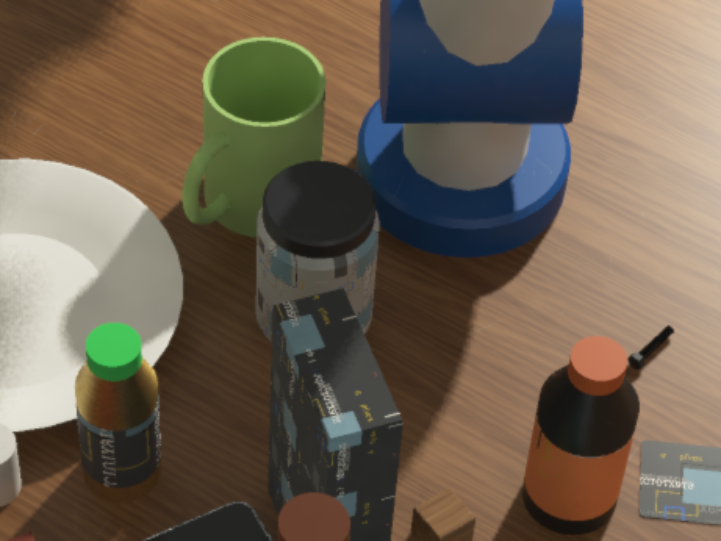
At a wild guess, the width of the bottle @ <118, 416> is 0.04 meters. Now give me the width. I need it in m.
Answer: 0.05 meters
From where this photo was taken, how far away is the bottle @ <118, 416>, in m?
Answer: 1.26 meters
